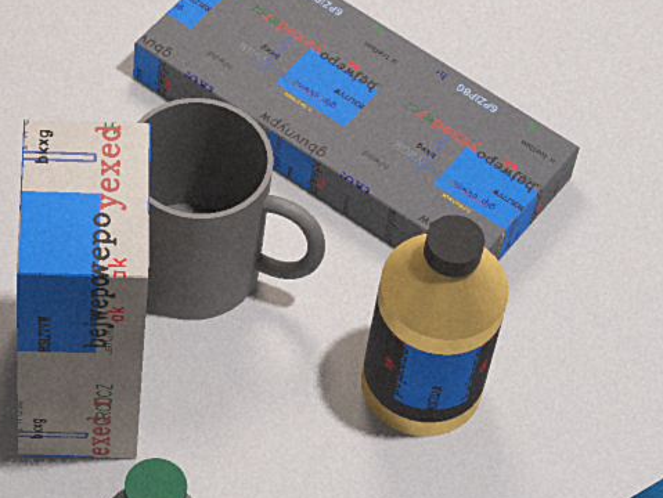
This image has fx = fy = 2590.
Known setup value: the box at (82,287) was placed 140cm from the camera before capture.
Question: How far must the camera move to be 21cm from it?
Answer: 119cm

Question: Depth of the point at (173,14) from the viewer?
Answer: 171cm

